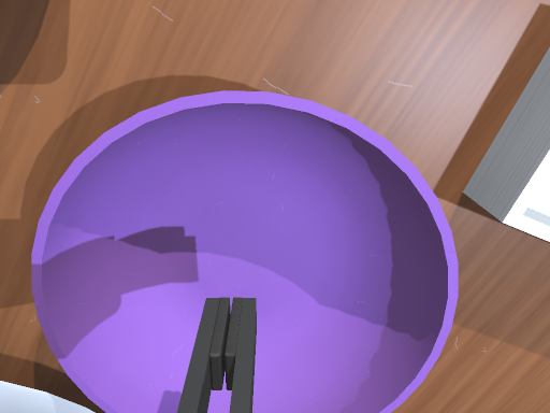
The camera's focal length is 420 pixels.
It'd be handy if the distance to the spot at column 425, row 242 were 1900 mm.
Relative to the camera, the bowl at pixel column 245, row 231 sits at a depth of 155 mm.
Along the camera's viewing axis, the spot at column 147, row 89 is 141 mm out.
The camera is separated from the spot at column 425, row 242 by 129 mm.
